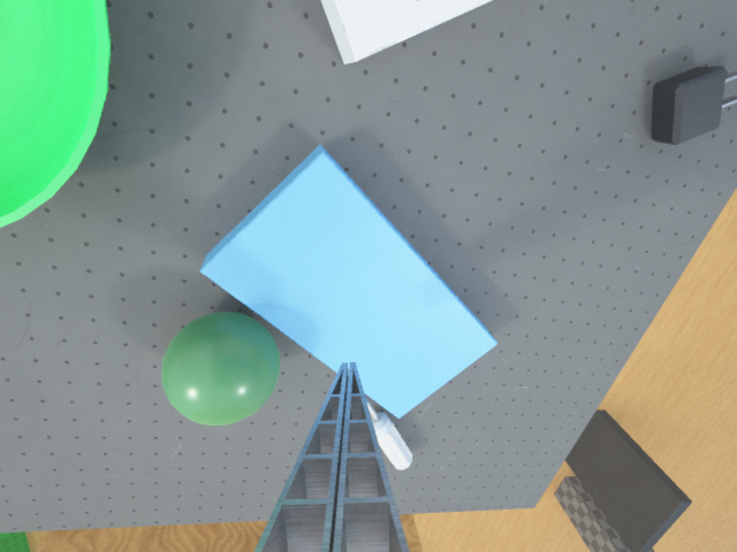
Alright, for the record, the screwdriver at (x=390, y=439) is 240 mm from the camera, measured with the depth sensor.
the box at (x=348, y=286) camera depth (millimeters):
179
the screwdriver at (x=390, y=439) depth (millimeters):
240
